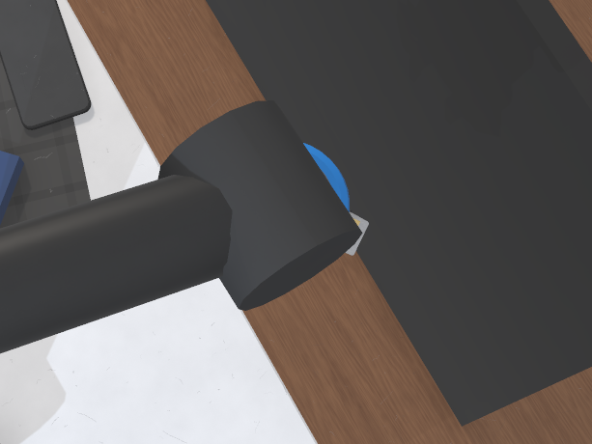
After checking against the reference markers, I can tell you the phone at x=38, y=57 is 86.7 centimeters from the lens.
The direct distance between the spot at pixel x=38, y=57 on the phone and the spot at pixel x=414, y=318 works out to 56.9 centimeters.
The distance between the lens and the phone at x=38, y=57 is 86.7 centimeters.
